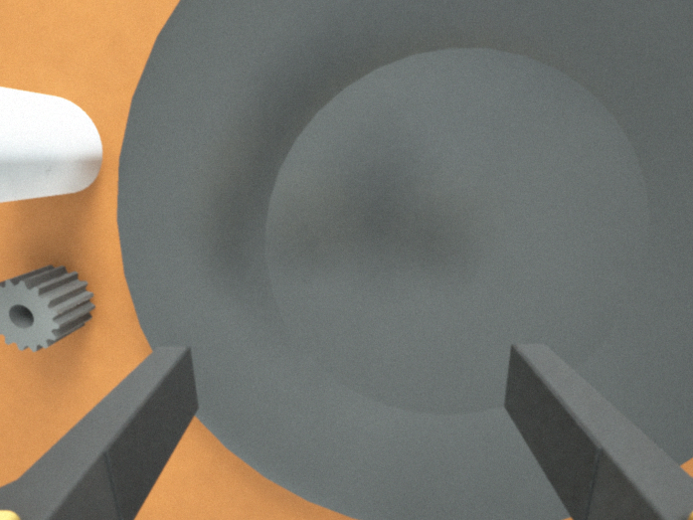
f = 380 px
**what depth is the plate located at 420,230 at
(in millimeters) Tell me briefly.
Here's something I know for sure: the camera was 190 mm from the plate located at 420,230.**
From what you told me, 190 mm.

